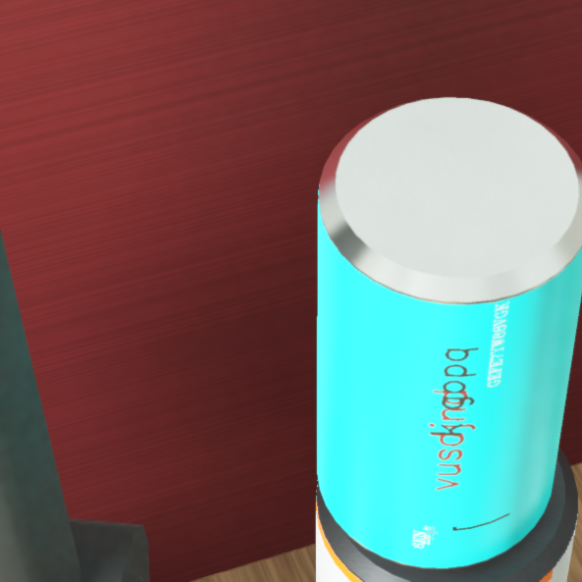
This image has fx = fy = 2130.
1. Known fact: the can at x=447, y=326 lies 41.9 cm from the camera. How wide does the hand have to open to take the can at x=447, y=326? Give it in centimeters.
approx. 5.4 centimeters
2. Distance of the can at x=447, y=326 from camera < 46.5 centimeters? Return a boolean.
true
